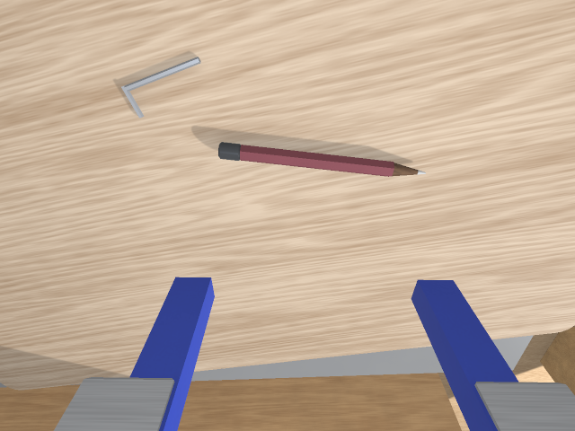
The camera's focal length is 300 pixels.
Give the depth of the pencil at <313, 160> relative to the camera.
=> about 0.185 m
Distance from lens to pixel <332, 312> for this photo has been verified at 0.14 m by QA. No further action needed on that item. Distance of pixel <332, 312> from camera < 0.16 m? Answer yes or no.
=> yes
